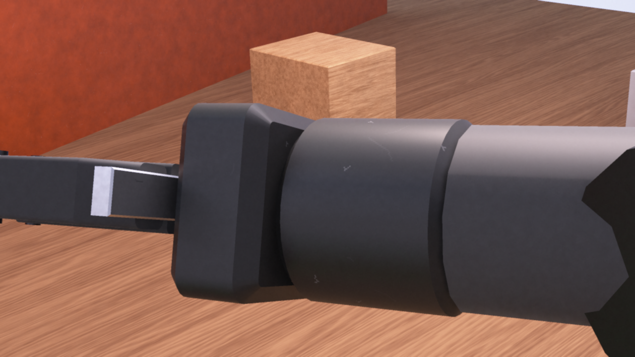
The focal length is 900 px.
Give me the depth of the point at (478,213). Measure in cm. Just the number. 20.5
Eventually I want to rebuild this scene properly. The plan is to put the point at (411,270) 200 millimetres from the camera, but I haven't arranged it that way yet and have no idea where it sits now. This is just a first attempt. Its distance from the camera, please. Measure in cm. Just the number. 21.3
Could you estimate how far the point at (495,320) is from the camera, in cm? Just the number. 221.3
